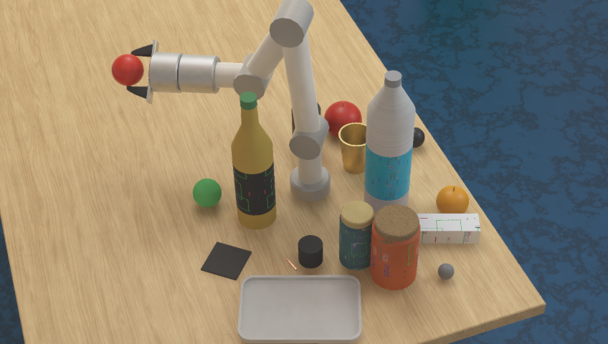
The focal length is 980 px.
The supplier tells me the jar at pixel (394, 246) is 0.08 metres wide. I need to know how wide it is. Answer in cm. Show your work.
Physical size ~ 8.0 cm (from the question)
There's nothing to calculate: the width is 8.0 cm.
